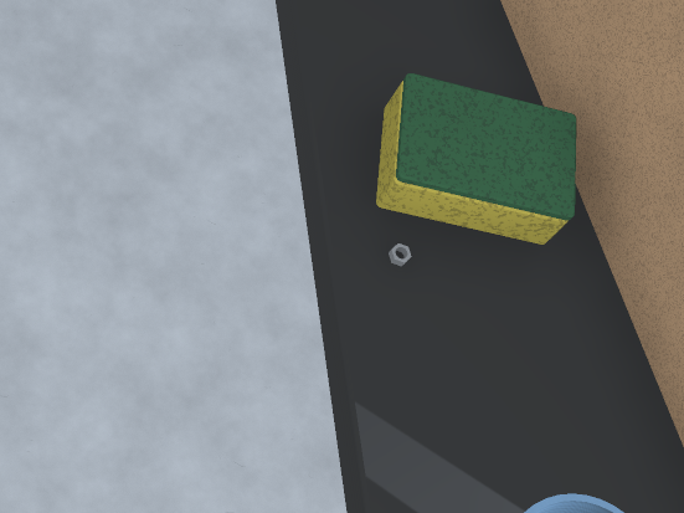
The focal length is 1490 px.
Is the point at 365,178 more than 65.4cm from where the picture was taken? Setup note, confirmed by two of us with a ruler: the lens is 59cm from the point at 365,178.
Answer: nope
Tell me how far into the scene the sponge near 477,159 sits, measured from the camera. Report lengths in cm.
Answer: around 57.5cm
